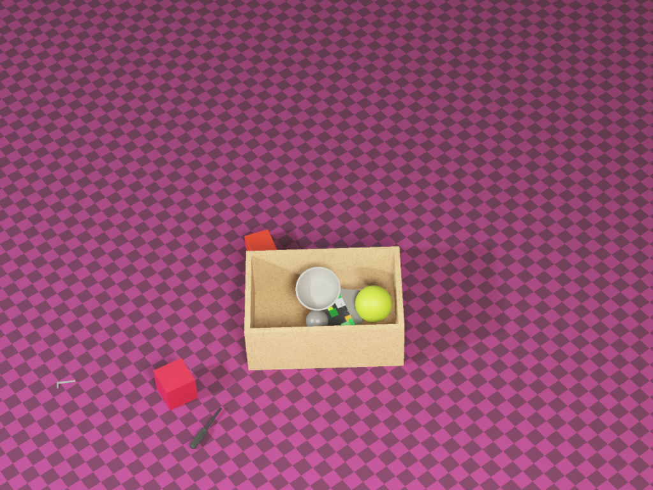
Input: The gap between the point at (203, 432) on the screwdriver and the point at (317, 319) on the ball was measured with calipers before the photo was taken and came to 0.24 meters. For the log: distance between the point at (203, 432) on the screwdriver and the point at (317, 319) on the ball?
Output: 0.24 meters
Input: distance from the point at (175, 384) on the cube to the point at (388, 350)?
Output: 0.32 meters
